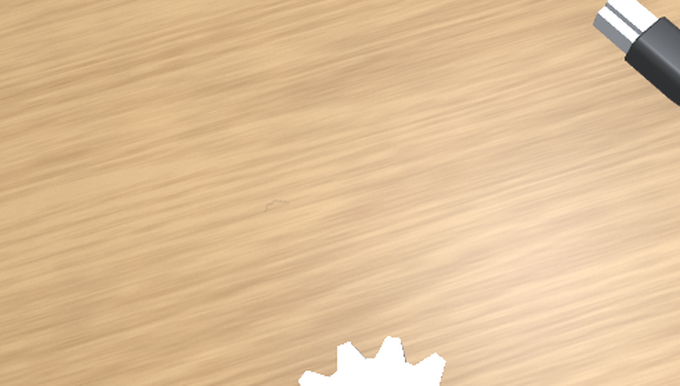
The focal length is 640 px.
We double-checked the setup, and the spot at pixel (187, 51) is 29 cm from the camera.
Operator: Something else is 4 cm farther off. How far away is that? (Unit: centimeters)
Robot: 33 cm
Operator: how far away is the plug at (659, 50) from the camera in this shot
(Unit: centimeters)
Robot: ~24.3 cm
